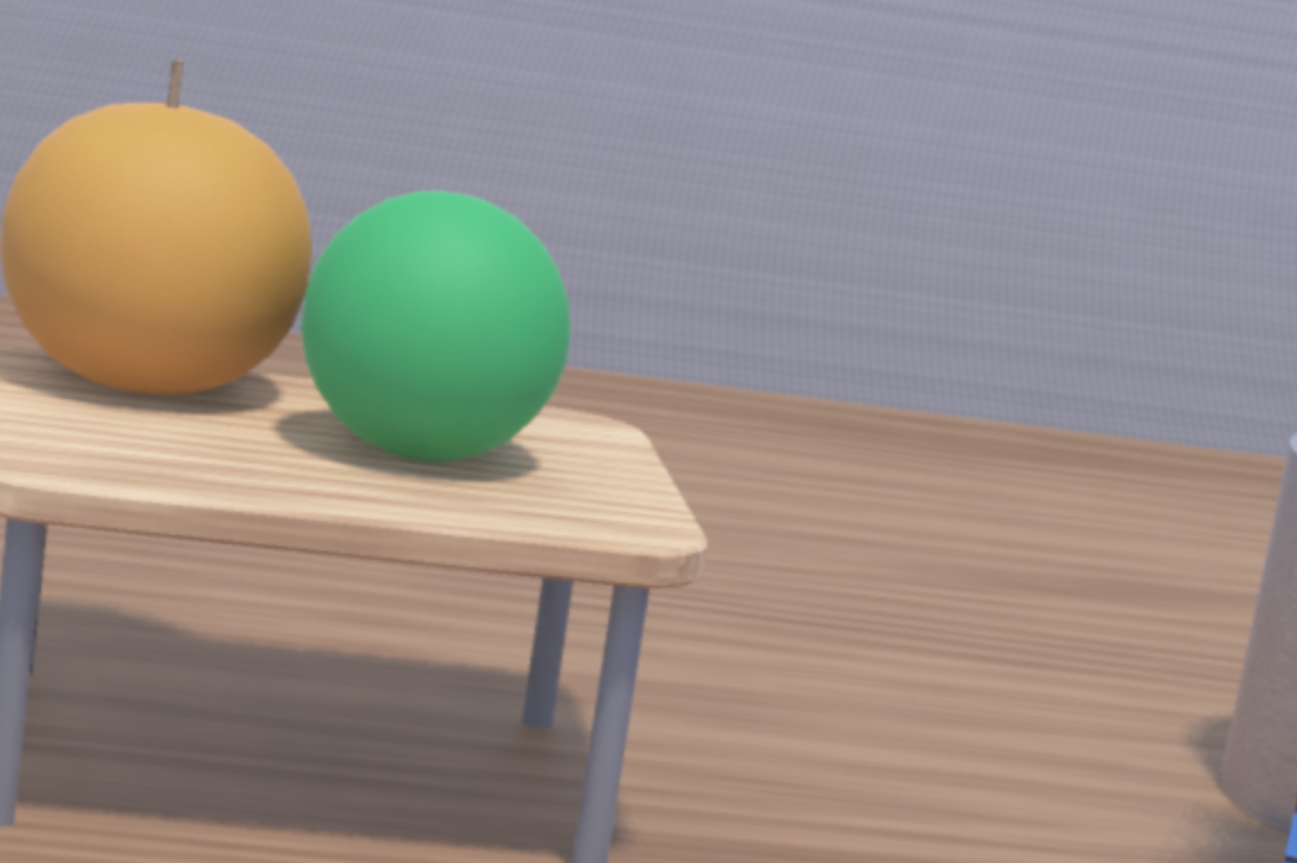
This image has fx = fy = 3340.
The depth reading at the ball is 67.9 cm.
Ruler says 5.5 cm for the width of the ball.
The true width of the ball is 5.5 cm.
